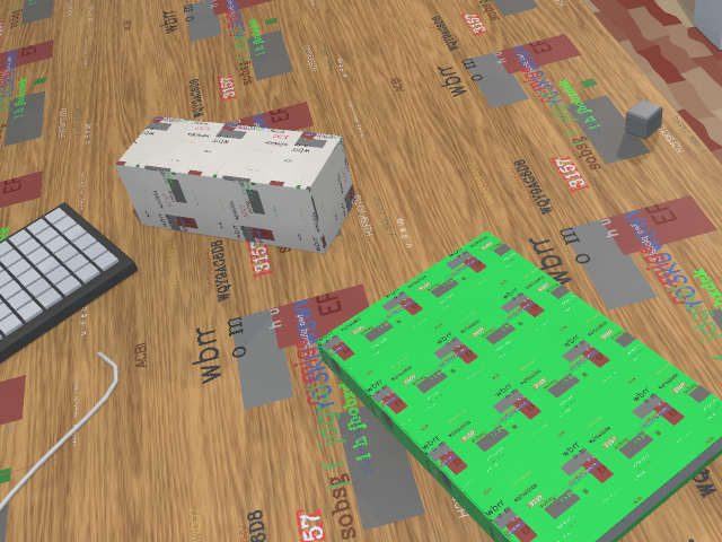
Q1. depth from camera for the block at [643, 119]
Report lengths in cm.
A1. About 79 cm

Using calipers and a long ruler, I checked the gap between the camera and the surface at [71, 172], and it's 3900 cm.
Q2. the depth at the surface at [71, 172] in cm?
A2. Roughly 91.5 cm. The 3900 cm figure must have the wrong number or unit.

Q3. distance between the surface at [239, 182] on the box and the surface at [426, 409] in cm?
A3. About 25.8 cm

